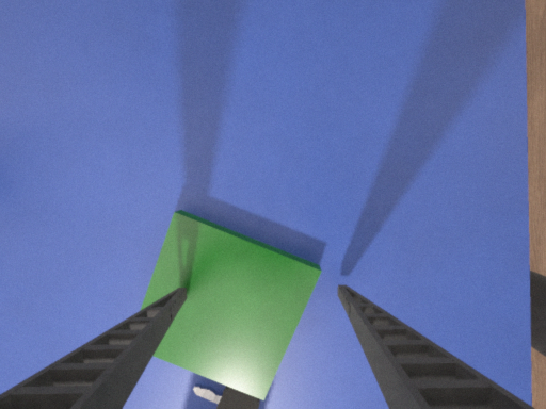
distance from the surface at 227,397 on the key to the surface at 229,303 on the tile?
6.7 centimetres.

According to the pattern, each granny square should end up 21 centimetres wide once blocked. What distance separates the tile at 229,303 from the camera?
14.2 centimetres.

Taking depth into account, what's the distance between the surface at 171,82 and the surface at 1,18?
10.1 centimetres.

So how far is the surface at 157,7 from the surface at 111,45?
3.2 centimetres.

